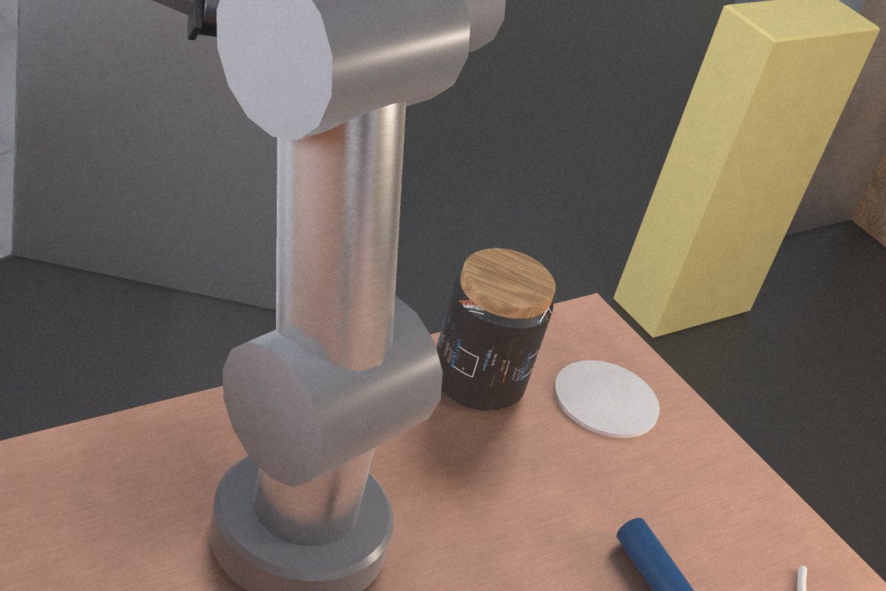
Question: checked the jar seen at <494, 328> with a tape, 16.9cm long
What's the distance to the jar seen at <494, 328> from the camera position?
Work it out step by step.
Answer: True span ≈ 16.9 cm (your figure)
Opposite edges: (471, 408), (516, 251)
Span in pixels = sqrt((516 - 471)^2 + (408 - 251)^2) = 163 px
Focal length ≈ 1310 px
Depth = focal length * true span / span in pixels = 1310 * 16.9 / 163 = 135.8 cm
